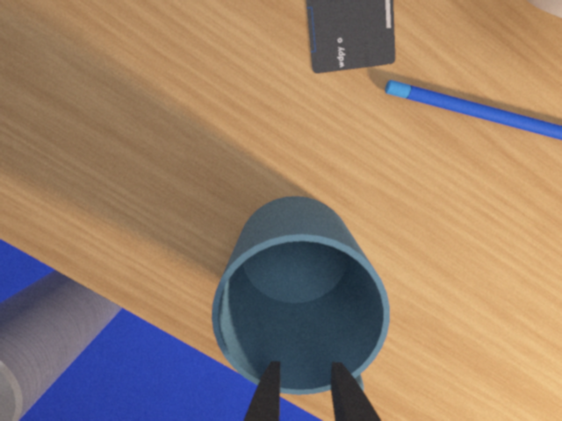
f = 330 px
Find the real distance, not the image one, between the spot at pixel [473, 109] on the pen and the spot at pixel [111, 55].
Straight line: 237 millimeters.
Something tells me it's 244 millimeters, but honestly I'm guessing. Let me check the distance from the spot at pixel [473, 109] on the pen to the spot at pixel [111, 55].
It comes to 237 millimeters.
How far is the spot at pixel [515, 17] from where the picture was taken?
The camera is 210 millimeters from the spot at pixel [515, 17].
